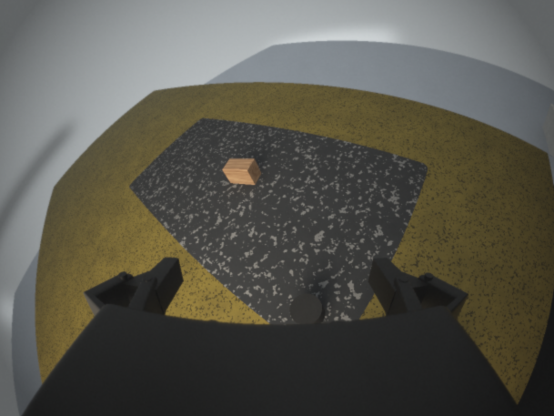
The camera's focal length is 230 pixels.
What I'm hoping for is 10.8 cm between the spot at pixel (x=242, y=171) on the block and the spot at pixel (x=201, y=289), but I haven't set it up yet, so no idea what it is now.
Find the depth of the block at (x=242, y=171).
31.7 cm.
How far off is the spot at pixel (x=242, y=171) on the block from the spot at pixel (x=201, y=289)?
16.8 cm.
